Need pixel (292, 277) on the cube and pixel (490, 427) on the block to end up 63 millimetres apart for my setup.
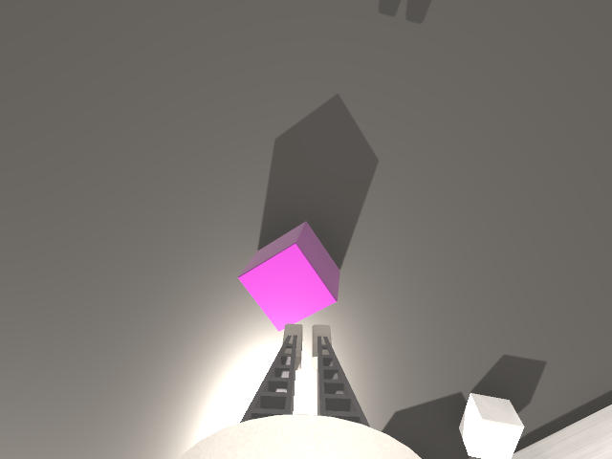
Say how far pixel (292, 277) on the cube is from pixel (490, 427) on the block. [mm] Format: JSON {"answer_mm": 194}
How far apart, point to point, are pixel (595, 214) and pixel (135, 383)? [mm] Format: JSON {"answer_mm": 408}
